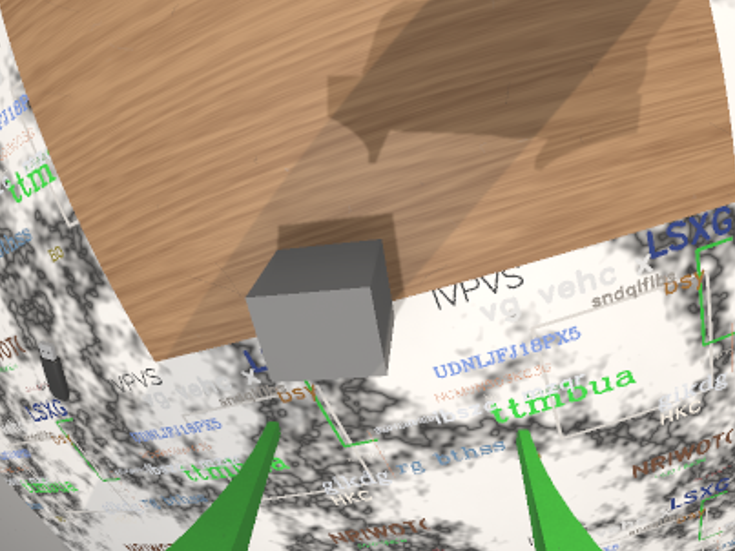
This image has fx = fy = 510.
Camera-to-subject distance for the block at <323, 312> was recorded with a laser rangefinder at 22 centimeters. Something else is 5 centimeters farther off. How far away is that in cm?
Going by the figure you gave, it's 27 centimeters.

